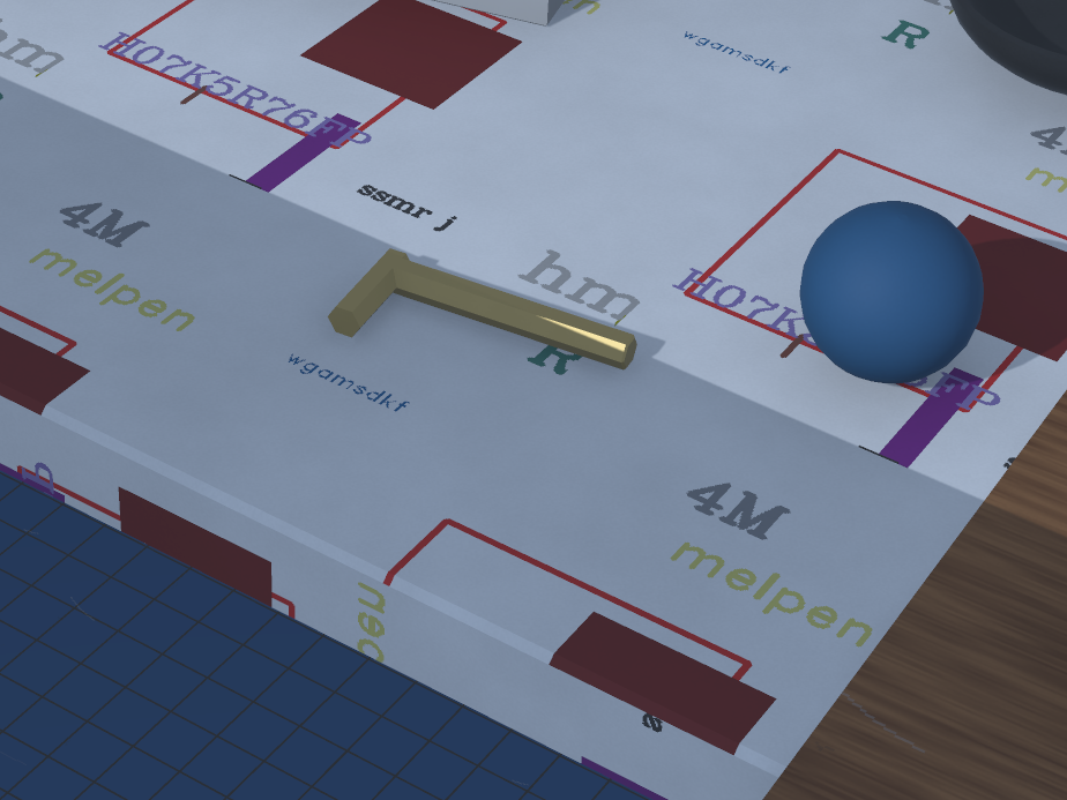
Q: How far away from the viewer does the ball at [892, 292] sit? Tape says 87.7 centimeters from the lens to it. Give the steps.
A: Distance: about 87.7 cm (from the question)
There's nothing to calculate: the depth is 87.7 cm.
